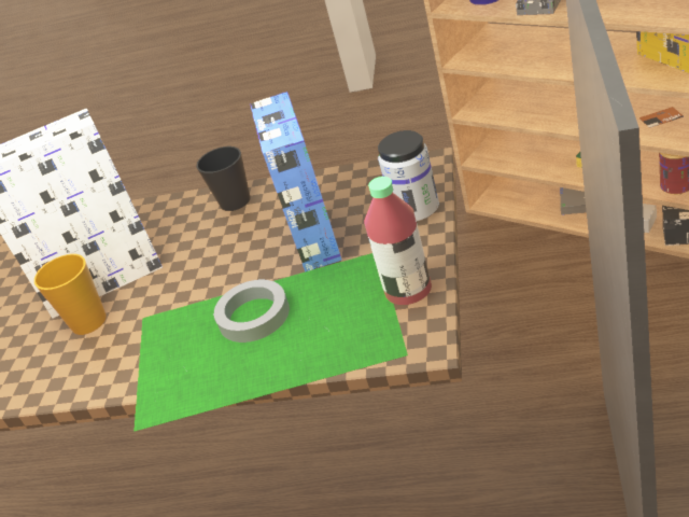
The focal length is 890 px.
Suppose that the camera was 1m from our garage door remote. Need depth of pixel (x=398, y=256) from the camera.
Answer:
Estimated at 1.19m.
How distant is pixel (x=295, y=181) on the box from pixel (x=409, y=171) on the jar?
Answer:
Roughly 0.18m in a straight line.
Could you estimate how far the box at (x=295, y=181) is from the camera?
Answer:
1.262m or so.
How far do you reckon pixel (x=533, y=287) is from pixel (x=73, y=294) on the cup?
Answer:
Around 1.251m.
